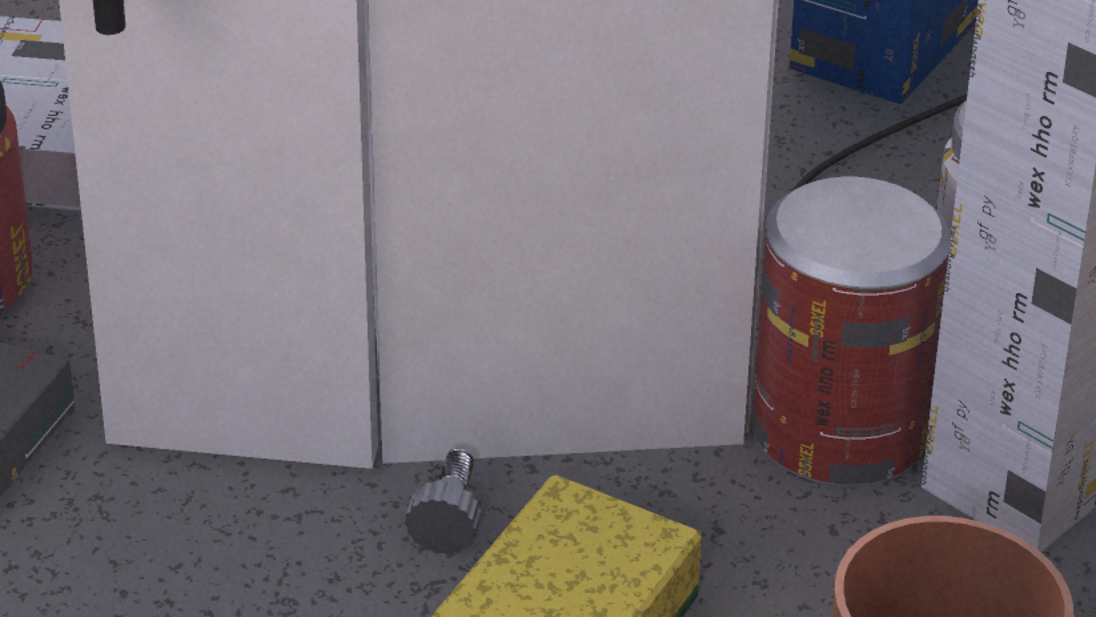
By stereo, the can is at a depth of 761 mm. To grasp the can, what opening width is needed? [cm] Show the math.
Depth = 76.1 cm, as given
Opposite edges: (760, 321), (938, 342)
Size in pixels = sqrt((938 - 760)^2 + (342 - 321)^2) = 179 px
Focal length: about 2490 px
Physical size = depth * size in pixels / focal length = 76.1 * 179 / 2490 = 5.5 cm
